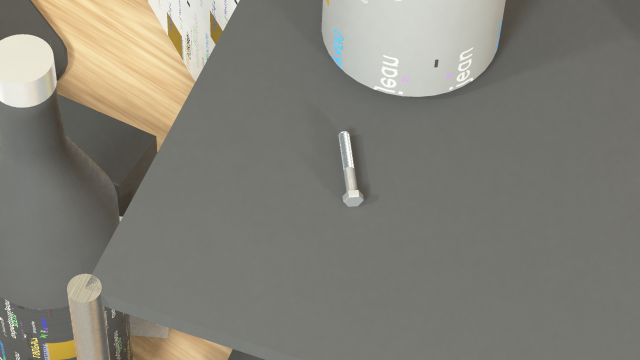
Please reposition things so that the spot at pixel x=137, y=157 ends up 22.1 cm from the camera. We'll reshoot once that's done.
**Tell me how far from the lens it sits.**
109.7 cm.

